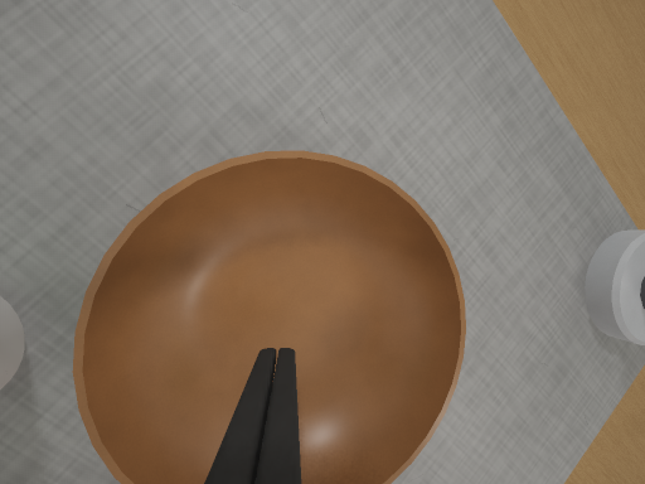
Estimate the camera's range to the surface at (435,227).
Close to 13.2 cm.

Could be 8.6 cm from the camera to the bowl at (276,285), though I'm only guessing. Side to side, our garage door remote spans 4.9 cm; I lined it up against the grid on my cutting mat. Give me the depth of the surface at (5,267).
12.9 cm from the camera.

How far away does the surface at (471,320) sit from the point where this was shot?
That's 19.4 cm.

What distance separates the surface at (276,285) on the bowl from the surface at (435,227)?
~8.9 cm

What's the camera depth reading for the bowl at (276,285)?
The bowl at (276,285) sits about 15.6 cm away.

